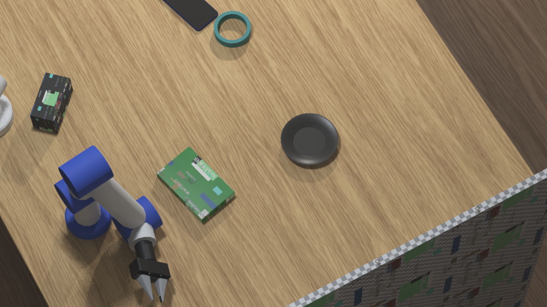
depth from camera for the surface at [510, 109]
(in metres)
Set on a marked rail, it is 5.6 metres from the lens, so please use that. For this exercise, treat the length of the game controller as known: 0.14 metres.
5.6 metres.
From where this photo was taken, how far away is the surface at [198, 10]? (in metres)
About 4.73 metres.
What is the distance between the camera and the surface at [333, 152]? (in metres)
About 4.54 metres.
